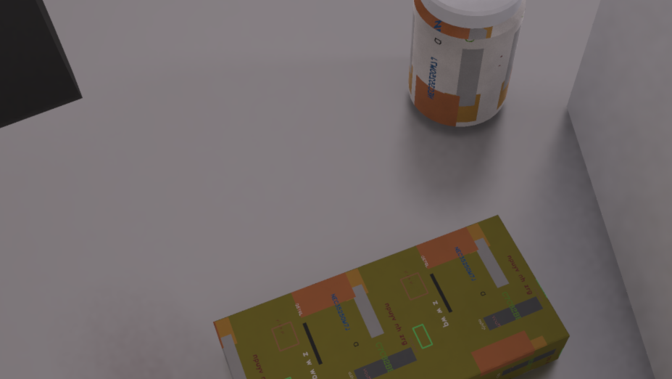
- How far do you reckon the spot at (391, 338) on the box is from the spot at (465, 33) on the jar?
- Somewhere around 19.9 centimetres.
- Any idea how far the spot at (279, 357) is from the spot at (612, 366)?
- Roughly 20.7 centimetres in a straight line.
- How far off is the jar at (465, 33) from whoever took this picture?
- I'd estimate 52.1 centimetres.
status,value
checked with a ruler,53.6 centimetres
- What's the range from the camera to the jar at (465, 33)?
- It's 53.6 centimetres away.
